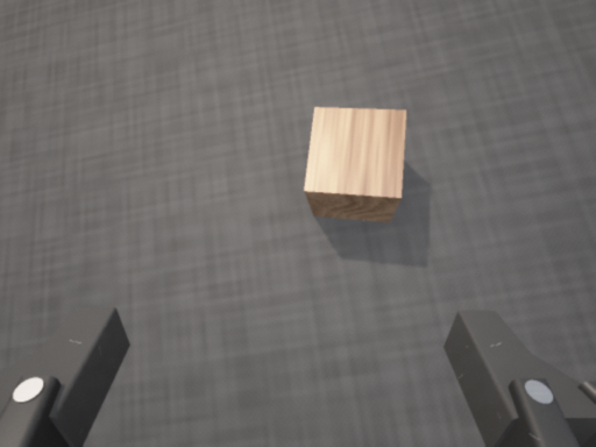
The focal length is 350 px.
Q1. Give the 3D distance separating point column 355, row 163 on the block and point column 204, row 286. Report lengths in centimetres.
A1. about 10.3 cm

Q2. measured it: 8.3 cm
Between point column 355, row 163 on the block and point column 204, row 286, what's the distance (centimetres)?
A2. 8.3 cm

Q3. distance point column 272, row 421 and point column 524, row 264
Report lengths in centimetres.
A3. about 11.4 cm

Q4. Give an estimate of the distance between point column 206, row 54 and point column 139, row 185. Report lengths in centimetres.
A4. about 7.7 cm

